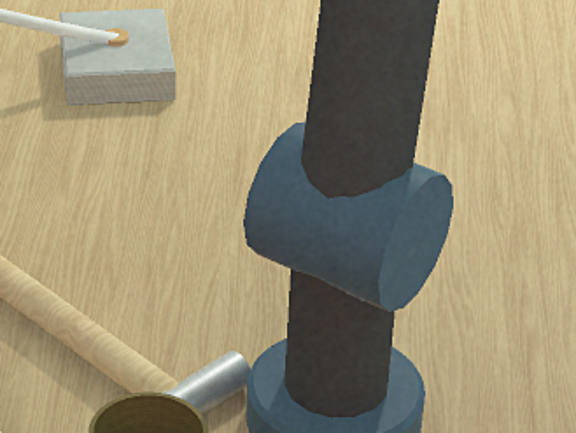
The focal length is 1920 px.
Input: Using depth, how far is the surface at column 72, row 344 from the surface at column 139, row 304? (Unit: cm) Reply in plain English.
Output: Roughly 8 centimetres in a straight line.
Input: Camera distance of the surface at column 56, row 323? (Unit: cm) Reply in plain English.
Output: The camera is 133 centimetres from the surface at column 56, row 323.
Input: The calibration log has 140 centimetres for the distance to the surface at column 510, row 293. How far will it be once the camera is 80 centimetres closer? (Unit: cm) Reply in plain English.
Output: Going by the figure you gave, it's 60 centimetres.
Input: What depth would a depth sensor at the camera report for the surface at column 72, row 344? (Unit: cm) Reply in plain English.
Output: 131 centimetres from the camera.
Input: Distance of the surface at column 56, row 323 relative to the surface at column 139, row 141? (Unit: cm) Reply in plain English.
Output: I get 26 centimetres.
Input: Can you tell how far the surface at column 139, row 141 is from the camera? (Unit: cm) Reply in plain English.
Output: That's 154 centimetres.
